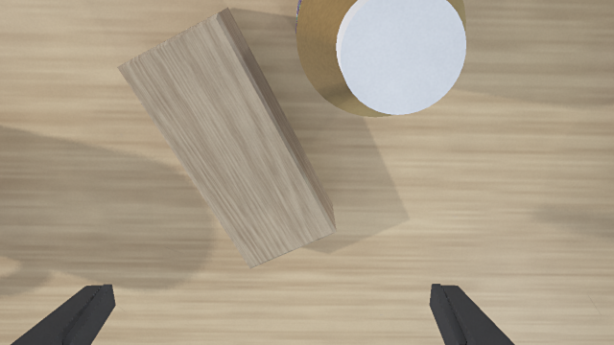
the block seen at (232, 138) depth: 7.7 in.
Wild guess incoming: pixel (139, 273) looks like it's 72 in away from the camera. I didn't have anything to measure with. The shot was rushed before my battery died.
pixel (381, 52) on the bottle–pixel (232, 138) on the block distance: 4 in.
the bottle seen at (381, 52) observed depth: 4.3 in.
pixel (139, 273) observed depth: 10.3 in.
